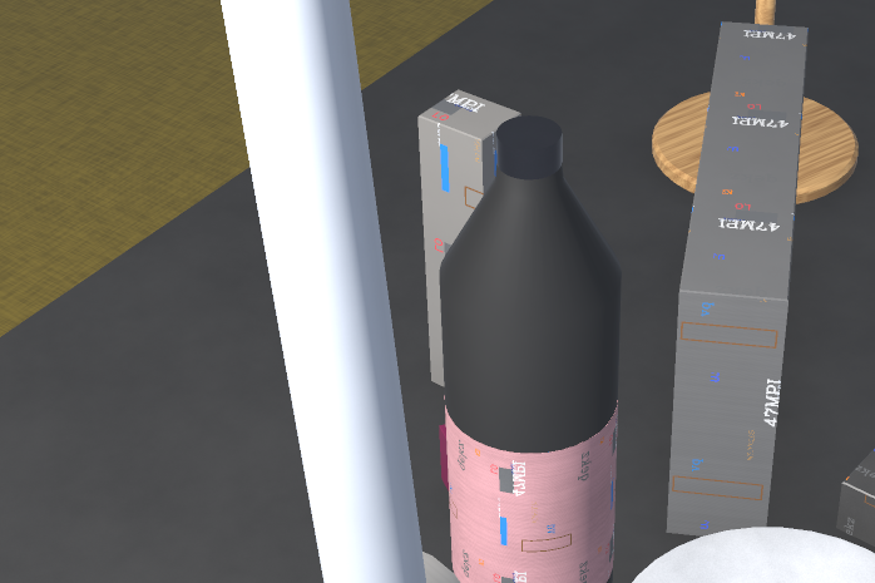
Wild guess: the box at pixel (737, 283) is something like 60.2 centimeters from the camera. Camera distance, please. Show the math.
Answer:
Physical span ≈ 5.7 cm
Edges: (682, 275), (789, 284)
Span in the image = √((789 - 682)² + (284 - 275)²) = 107 px
Focal length ≈ 1790 px
Distance = focal length × physical span / span in the image = 1790 × 5.7 / 107 = 95.4 cm
